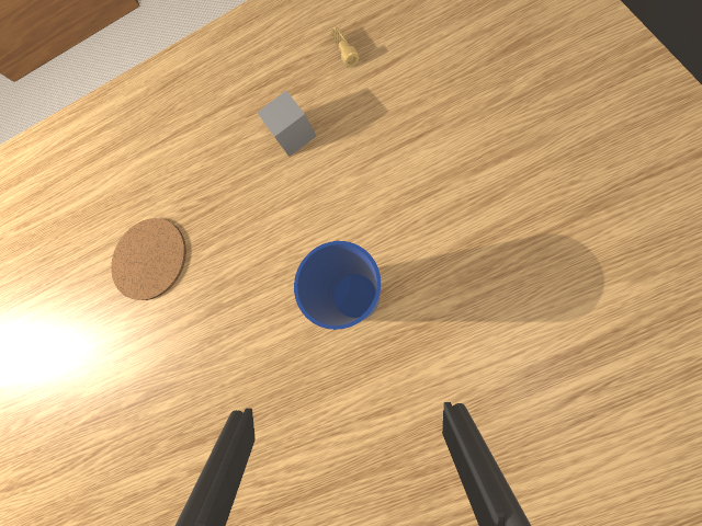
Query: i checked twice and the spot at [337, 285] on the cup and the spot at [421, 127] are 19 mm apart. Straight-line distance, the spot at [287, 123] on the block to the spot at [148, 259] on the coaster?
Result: approx. 22 cm
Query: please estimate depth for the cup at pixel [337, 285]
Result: approx. 33 cm
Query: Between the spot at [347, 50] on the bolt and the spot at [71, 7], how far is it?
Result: approx. 199 cm
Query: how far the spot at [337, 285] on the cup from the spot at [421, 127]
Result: About 19 cm, going by the photo. Is 19 mm a typo?
